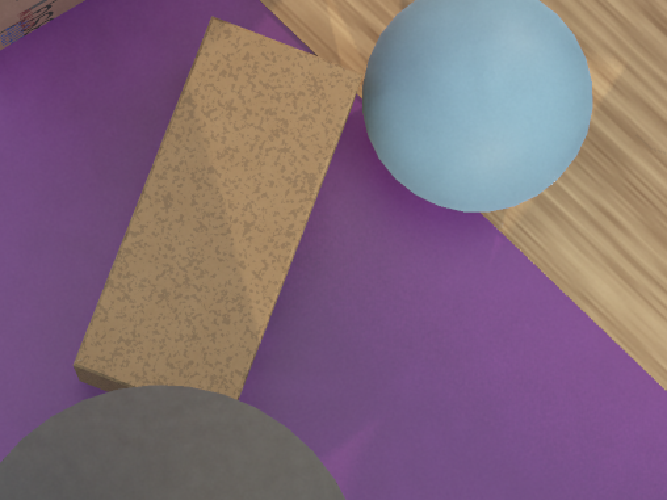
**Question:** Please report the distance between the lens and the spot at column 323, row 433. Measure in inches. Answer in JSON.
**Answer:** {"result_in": 32.6}

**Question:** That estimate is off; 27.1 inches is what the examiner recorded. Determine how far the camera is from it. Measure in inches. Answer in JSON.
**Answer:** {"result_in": 27.1}

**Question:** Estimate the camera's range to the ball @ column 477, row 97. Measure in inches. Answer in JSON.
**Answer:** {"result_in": 25.4}

